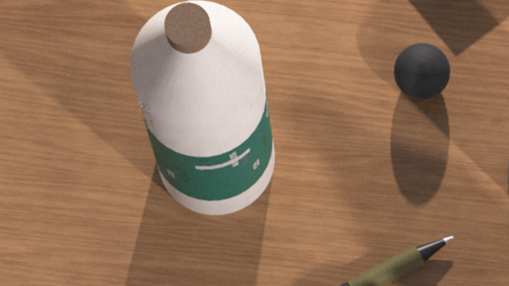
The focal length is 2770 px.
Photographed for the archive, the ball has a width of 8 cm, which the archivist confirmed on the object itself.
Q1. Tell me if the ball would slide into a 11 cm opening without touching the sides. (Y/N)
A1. Y

